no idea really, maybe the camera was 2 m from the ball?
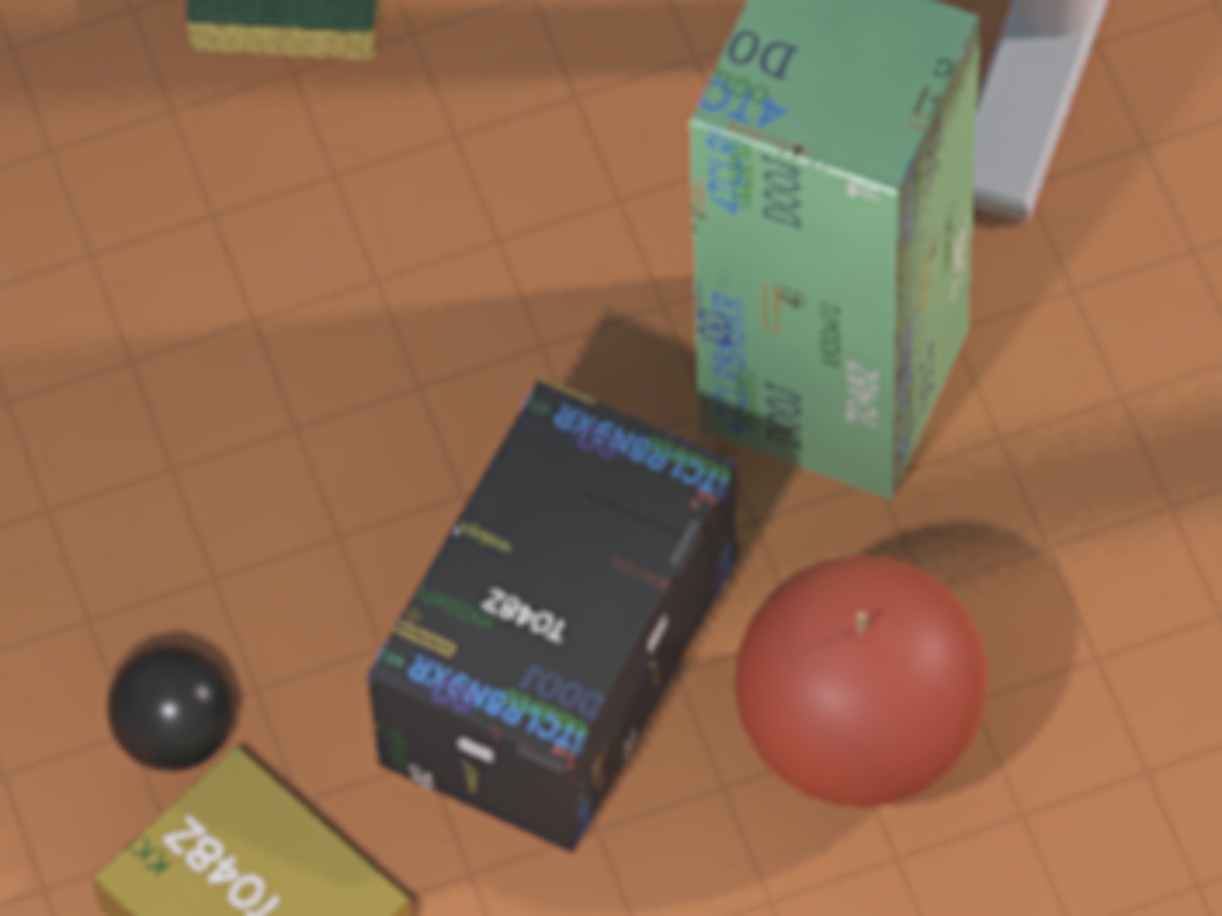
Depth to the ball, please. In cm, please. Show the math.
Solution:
True size ≈ 4.0 cm
Edge pixels: (127, 750), (213, 664)
Apparent size = √((213 − 127)² + (750 − 664)²) = 122 px
Focal length ≈ 7180 px
Depth = focal length × true size ÷ apparent size = 7180 × 4.0 ÷ 122 = 235.4 cm
